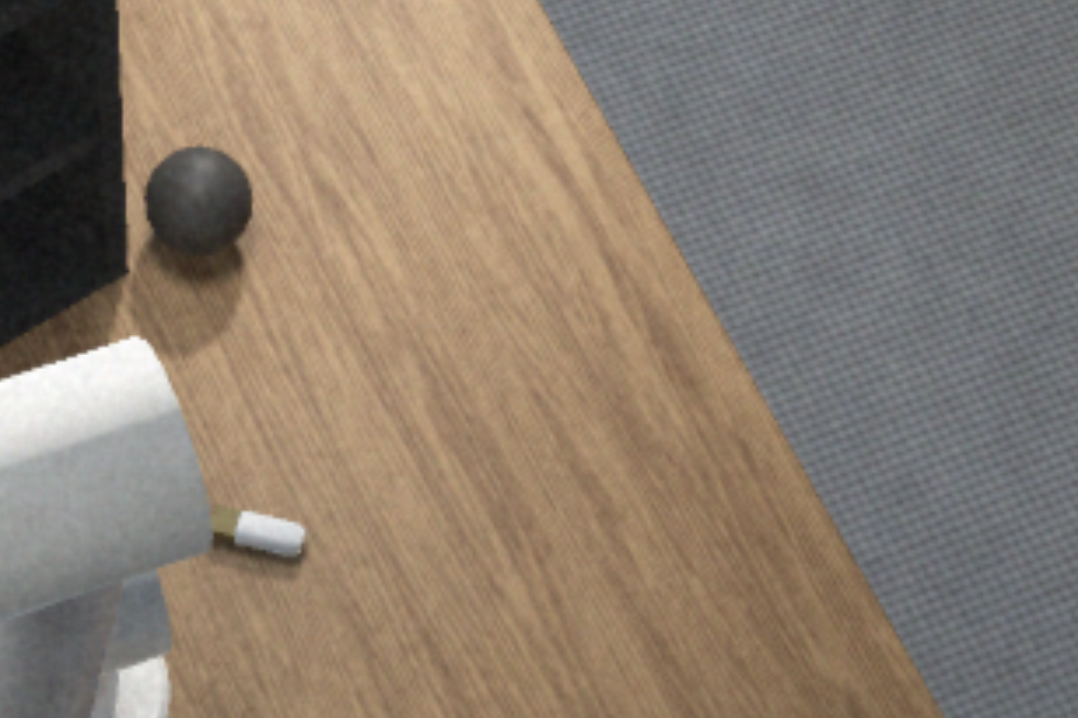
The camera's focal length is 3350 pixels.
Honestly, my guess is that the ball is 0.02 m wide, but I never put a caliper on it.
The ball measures 0.06 m across.
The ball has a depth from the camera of 2.02 m.
